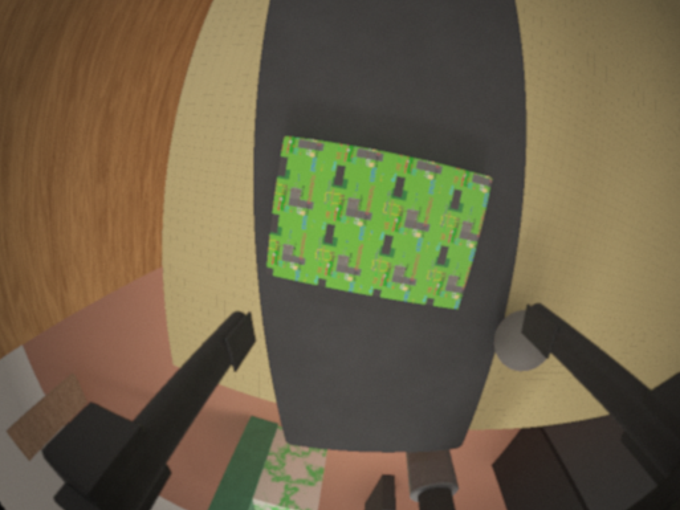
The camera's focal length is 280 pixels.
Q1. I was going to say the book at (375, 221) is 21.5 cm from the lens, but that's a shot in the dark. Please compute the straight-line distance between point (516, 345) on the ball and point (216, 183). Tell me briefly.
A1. Between point (516, 345) on the ball and point (216, 183), the distance is 33.7 cm.

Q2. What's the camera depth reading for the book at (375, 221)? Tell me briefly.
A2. Measured from the camera, the book at (375, 221) is 23.6 cm away.

